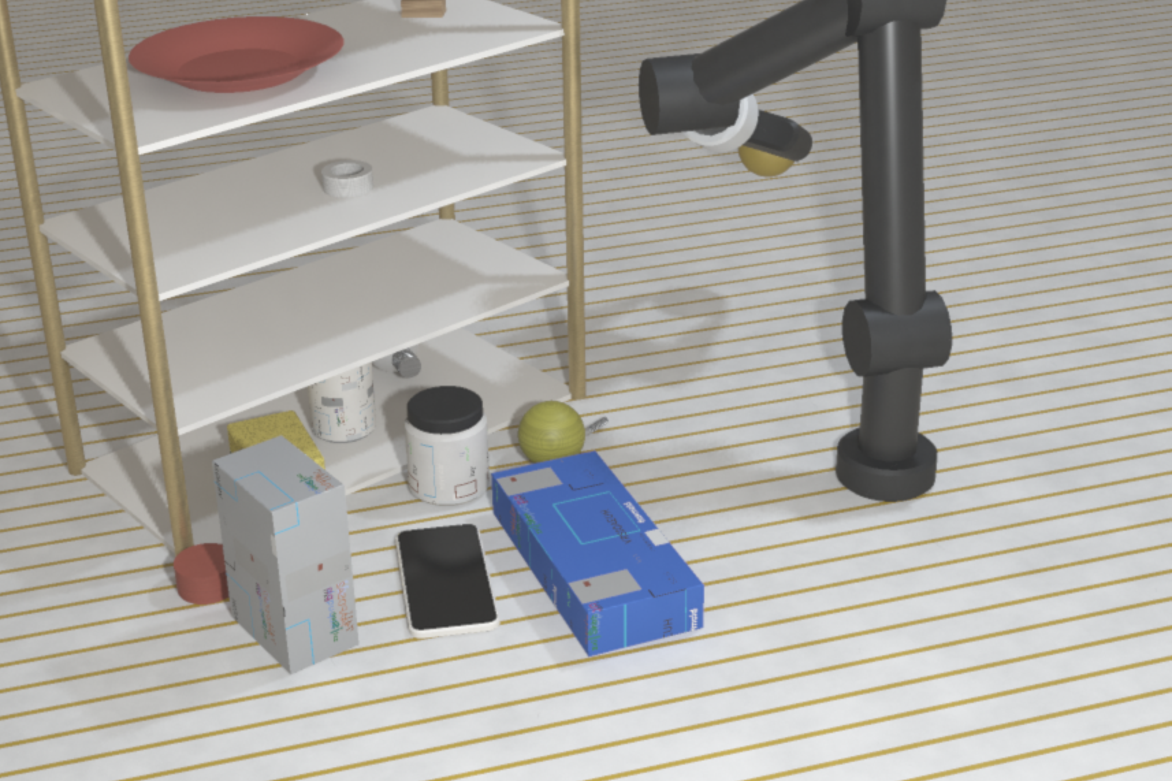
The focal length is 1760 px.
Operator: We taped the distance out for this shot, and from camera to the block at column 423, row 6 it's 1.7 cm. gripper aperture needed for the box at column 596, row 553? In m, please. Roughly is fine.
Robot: Roughly 0.1 m.
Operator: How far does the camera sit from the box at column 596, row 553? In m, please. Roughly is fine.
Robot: Roughly 1.5 m.
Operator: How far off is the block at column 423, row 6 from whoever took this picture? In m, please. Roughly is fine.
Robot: Roughly 1.7 m. The 1.7 cm figure must have the wrong number or unit.
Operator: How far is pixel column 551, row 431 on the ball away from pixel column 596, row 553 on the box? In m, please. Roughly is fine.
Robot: Roughly 0.2 m.
